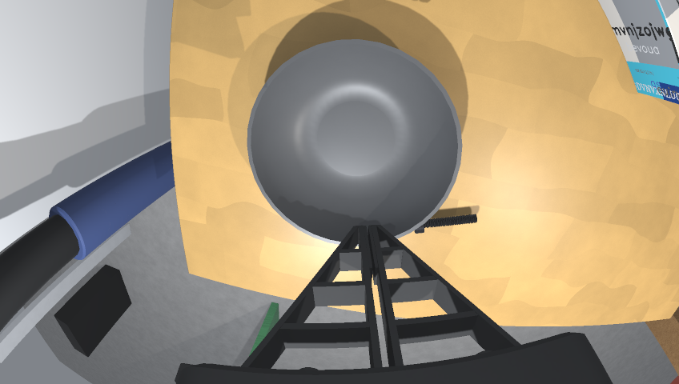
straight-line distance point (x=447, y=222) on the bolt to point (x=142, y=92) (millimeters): 689
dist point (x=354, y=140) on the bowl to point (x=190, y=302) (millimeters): 1806
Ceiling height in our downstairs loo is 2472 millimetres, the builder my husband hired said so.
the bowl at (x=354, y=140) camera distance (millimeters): 235
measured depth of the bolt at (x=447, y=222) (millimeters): 246
